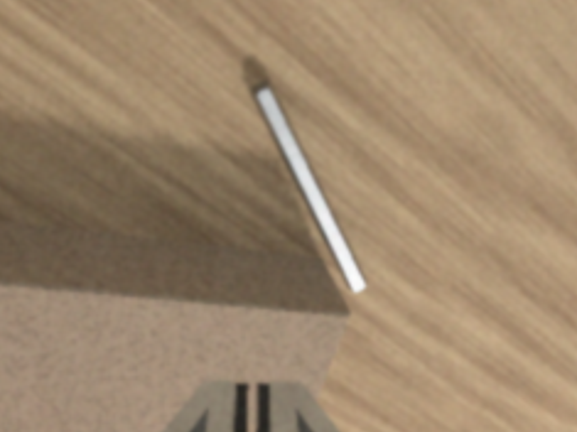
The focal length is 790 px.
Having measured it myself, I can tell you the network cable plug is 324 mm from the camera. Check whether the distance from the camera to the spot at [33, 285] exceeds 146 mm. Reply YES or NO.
YES
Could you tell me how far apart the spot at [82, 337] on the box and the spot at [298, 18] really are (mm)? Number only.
96
